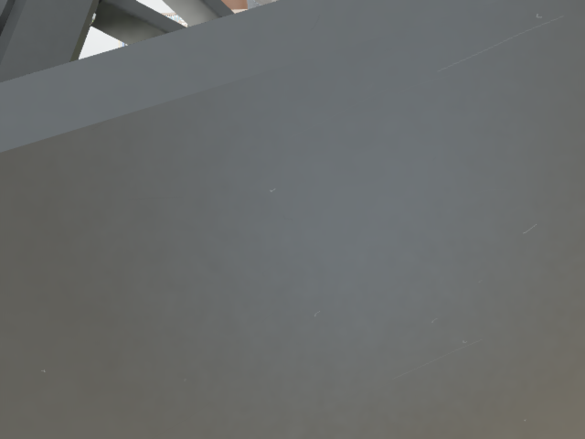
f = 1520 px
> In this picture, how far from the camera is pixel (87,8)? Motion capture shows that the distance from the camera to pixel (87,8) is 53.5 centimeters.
You said it's 53.5 centimeters.
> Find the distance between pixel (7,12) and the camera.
That's 51.8 centimeters.
